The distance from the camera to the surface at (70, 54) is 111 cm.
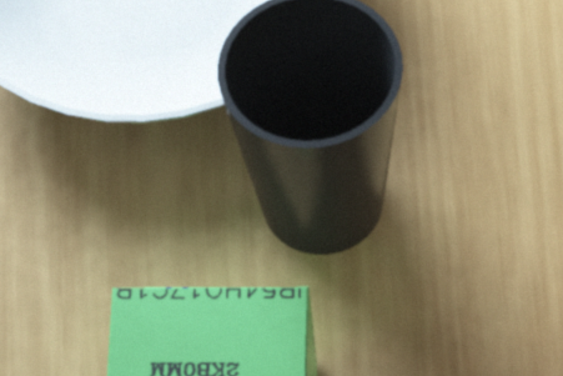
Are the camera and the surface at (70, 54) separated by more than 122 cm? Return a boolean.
false
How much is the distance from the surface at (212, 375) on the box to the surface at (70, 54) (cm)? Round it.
~18 cm
